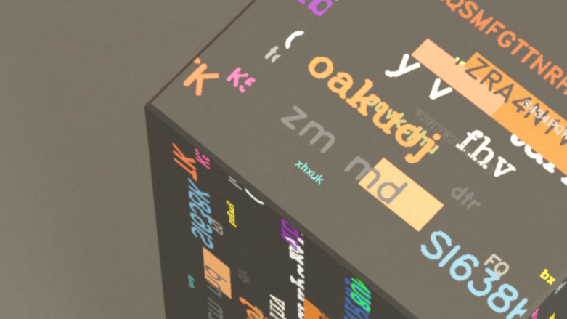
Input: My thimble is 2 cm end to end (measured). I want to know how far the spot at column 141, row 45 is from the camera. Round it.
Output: Around 77 cm.
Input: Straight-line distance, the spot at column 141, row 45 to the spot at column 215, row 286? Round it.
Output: I'd say 20 cm.
